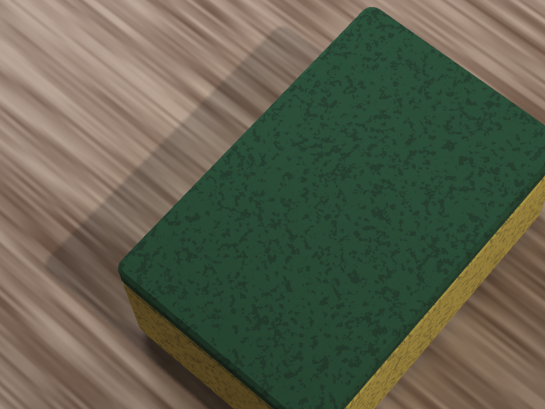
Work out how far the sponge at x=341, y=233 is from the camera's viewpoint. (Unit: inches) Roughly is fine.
12
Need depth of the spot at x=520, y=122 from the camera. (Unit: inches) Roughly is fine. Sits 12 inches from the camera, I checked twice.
12
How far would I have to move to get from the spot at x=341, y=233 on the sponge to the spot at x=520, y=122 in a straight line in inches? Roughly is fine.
2
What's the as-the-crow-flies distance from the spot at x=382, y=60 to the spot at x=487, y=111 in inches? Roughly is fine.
1
